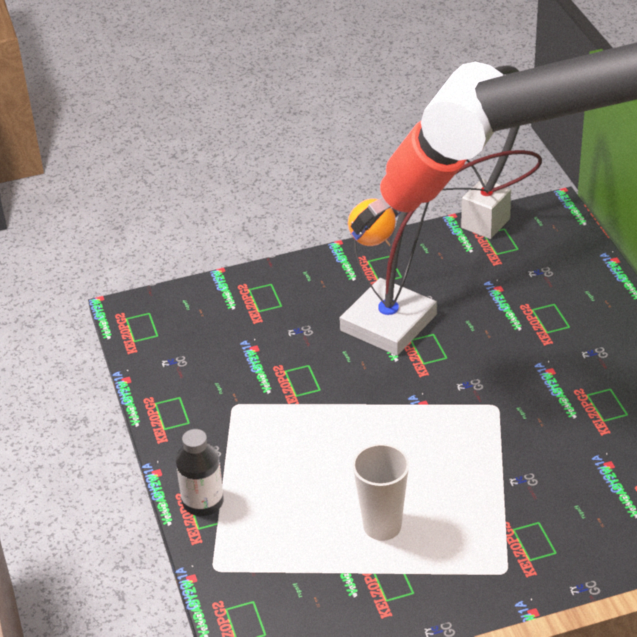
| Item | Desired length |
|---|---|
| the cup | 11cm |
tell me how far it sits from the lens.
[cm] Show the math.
Real span ≈ 12.4 cm
Edges: (380, 444), (380, 540)
Apparent span = 540 - 444 = 96 px
Focal length ≈ 1580 px
Depth = focal length × real span / apparent span = 1580 × 12.4 / 96 = 204.1 cm
